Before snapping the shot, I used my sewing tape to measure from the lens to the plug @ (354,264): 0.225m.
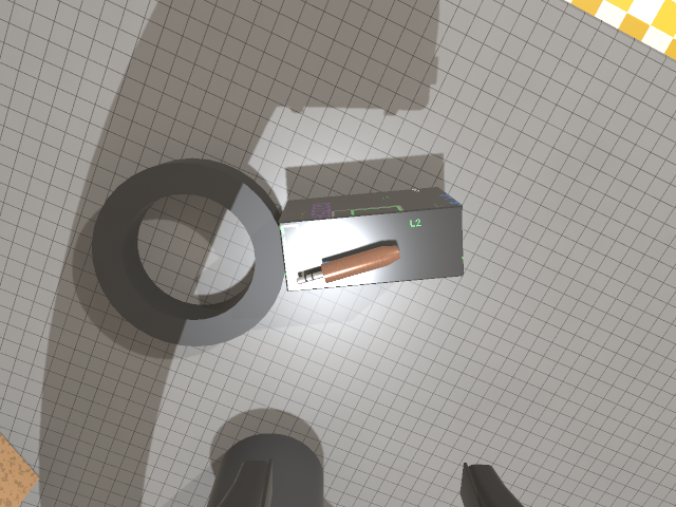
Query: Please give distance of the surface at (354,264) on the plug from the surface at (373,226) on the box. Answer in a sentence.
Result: A string stretched from the surface at (354,264) on the plug to the surface at (373,226) on the box would measure 0.02m.
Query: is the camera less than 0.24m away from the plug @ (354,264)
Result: Yes.
